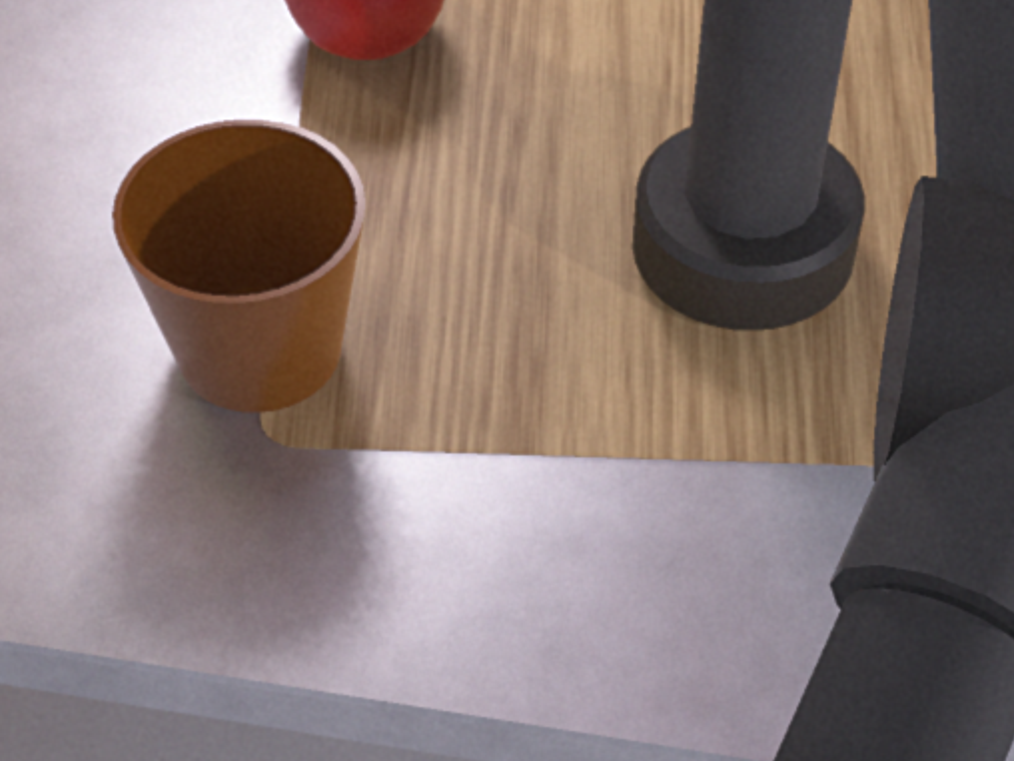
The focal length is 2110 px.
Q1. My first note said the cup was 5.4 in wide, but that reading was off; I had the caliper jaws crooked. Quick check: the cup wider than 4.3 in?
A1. no

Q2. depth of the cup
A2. 31.7 in

